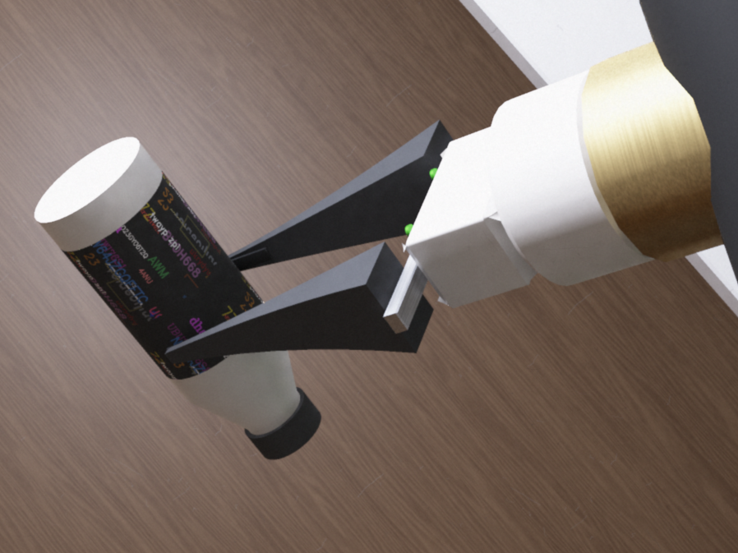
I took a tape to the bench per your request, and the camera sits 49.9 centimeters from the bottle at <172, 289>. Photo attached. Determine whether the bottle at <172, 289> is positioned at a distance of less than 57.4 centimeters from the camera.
yes
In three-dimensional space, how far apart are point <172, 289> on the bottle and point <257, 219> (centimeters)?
69.4 centimeters
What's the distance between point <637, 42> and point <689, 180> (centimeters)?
31 centimeters
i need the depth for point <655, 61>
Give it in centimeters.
41.8 centimeters
